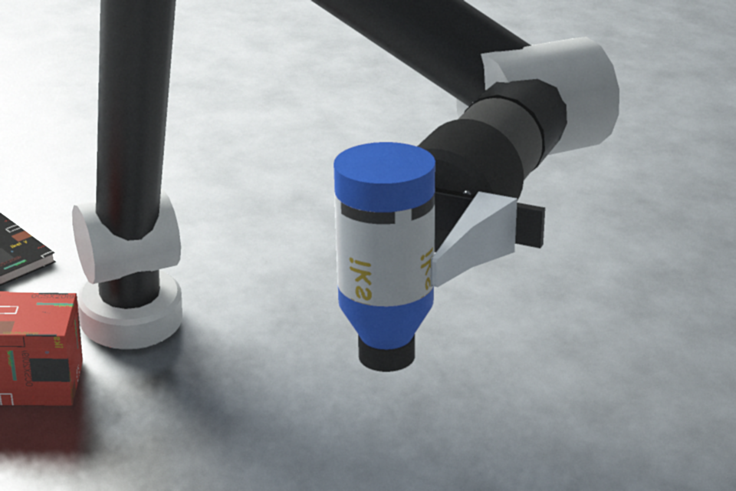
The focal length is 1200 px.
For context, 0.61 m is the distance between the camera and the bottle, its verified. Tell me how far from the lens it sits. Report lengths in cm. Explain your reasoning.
Depth = 61.0 cm (your figure)
So the depth is 61.0 cm.
